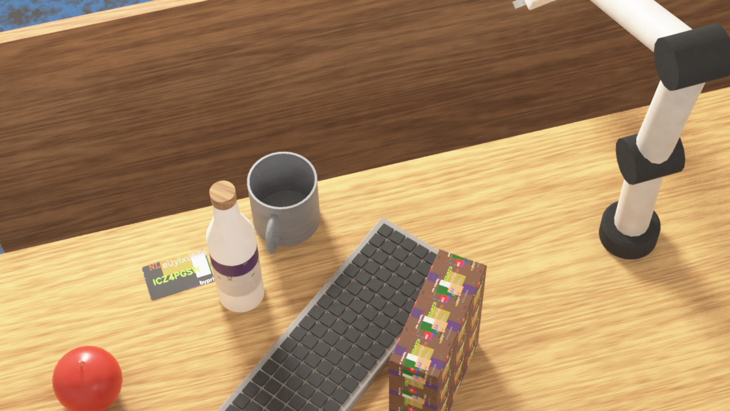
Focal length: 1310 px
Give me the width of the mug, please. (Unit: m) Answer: 0.09 m
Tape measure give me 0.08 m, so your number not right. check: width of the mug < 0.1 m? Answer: Yes
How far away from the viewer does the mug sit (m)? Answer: 1.63 m
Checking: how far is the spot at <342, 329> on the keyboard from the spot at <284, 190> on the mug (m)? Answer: 0.22 m
